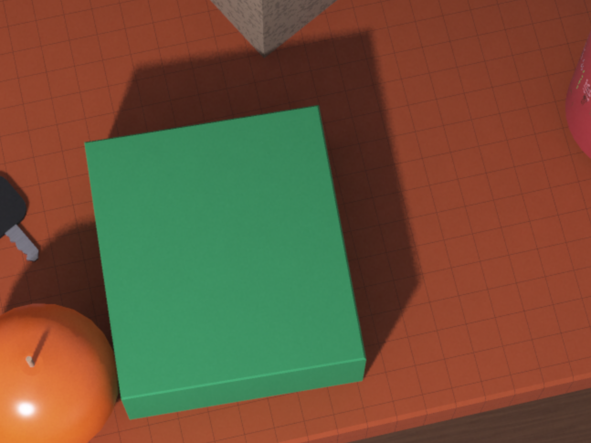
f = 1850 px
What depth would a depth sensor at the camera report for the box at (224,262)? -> 81 centimeters
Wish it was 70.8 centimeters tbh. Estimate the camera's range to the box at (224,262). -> 81 centimeters
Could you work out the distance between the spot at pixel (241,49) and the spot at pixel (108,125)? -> 7.4 centimeters
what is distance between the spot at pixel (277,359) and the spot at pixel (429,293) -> 9.3 centimeters
